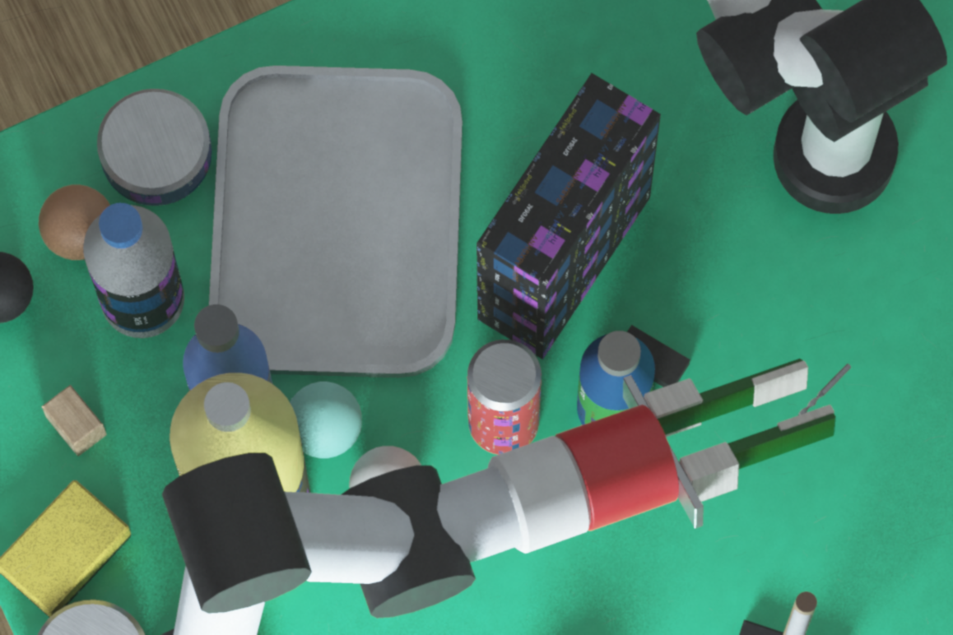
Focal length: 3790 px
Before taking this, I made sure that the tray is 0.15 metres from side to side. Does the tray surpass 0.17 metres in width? No.
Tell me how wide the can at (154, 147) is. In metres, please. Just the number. 0.07
